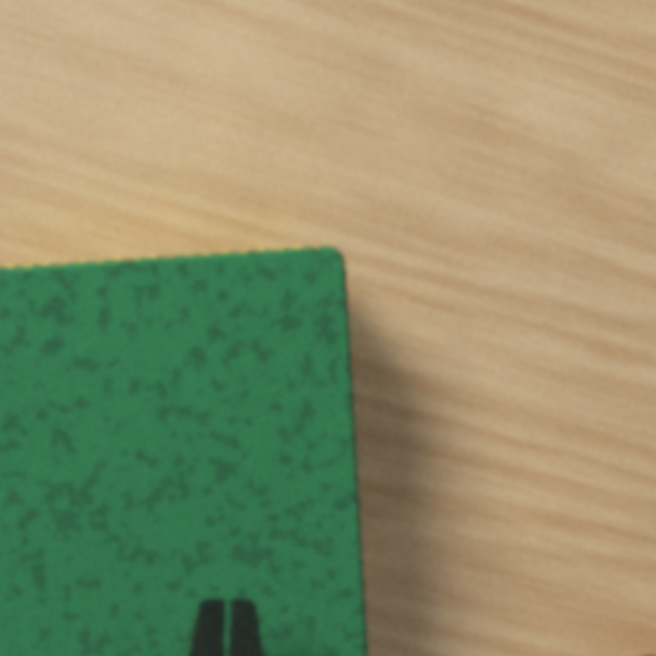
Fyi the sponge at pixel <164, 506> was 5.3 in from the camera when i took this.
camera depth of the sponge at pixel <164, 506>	5.3 in
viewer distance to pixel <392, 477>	6.6 in
